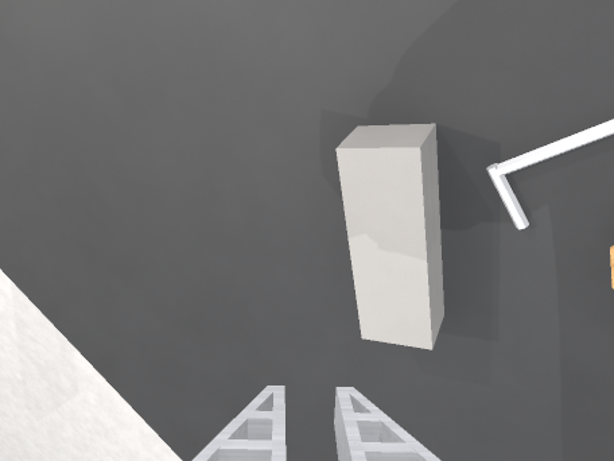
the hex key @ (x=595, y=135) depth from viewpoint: 0.197 meters.
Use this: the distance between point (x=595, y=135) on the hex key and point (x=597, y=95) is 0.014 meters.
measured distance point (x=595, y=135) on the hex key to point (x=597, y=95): 0.014 meters.
